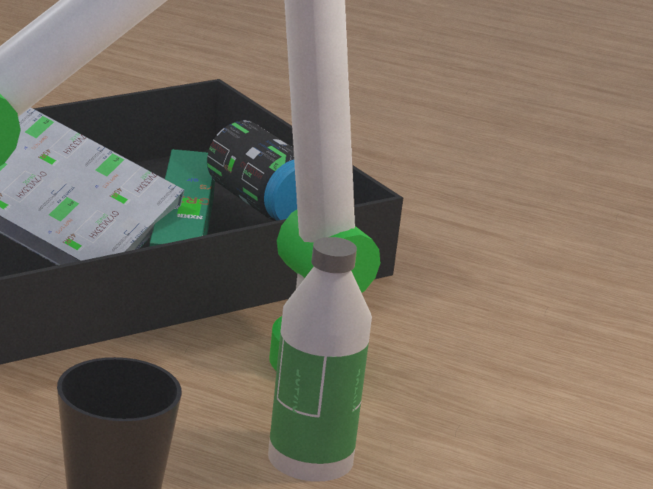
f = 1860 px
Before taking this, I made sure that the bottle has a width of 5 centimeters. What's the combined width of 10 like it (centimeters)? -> 50 centimeters.
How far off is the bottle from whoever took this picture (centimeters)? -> 105.2 centimeters.
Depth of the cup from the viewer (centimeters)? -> 98.2 centimeters.
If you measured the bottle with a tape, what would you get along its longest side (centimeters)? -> 14.7 centimeters.
